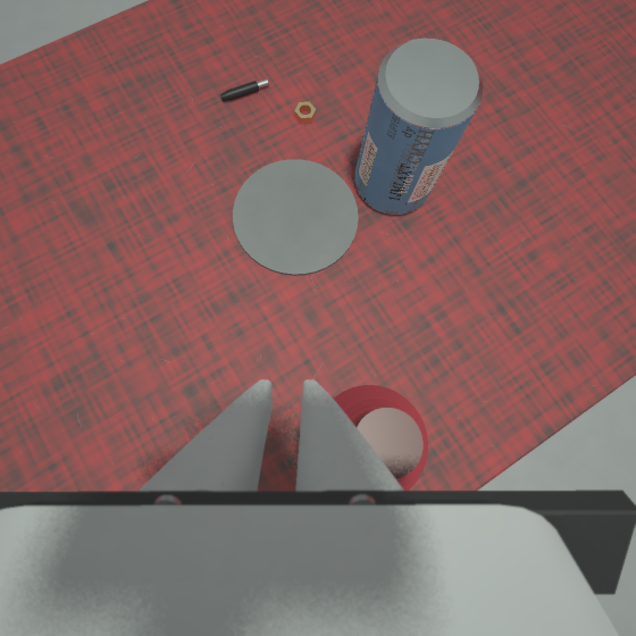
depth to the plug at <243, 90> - 418 millimeters
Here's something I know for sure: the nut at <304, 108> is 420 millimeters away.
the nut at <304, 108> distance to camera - 420 millimeters
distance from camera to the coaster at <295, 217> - 393 millimeters
